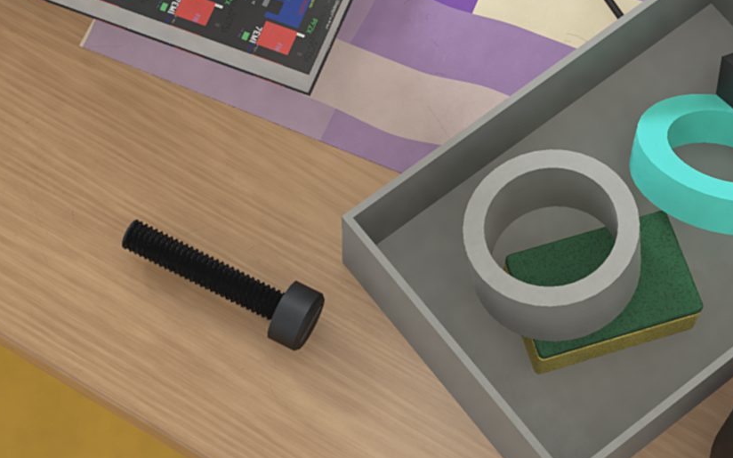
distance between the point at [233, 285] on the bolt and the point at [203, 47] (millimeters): 166
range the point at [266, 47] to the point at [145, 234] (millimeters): 141
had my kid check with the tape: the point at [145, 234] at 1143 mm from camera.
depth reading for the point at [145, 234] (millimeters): 1143
